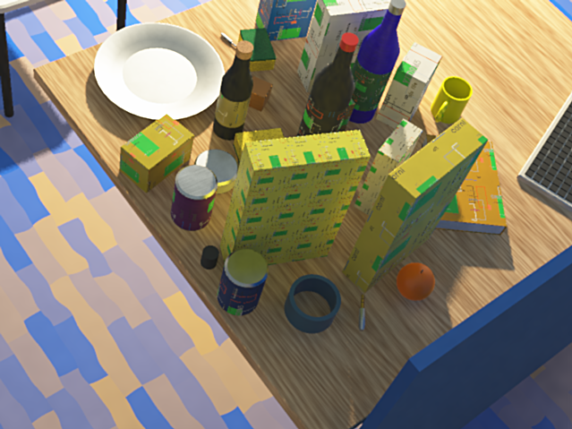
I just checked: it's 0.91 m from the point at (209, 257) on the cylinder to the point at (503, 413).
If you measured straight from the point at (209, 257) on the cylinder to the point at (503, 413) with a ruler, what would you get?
0.91 m, going by the figure you gave.
